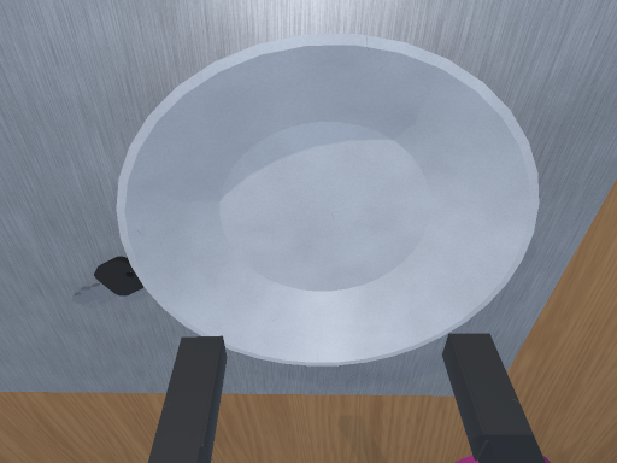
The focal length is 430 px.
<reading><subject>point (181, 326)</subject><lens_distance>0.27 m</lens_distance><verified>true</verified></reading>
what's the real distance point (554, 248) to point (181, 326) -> about 0.224 m
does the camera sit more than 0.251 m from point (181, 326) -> yes
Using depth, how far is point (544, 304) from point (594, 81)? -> about 0.139 m
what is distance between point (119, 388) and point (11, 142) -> about 0.2 m
